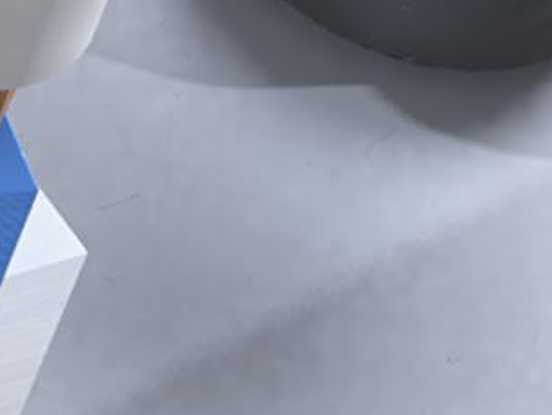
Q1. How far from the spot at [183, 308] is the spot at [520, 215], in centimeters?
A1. 10.9 cm

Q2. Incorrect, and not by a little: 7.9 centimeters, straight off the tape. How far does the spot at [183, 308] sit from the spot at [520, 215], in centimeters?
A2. 7.9 cm

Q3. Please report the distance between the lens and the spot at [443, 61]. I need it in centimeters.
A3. 79.4 cm

